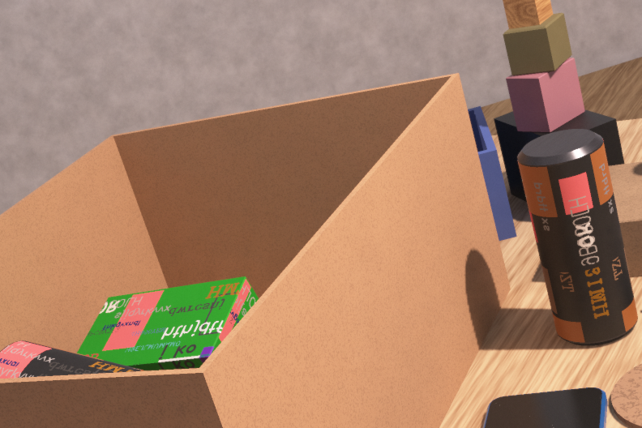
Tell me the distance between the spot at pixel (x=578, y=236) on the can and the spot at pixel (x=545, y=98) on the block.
23.9 centimeters
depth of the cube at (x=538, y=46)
92.3 centimeters
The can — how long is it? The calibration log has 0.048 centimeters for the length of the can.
About 14 centimeters, going by the photo. Is 0.048 centimeters a typo?
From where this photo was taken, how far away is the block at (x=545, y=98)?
93.3 centimeters
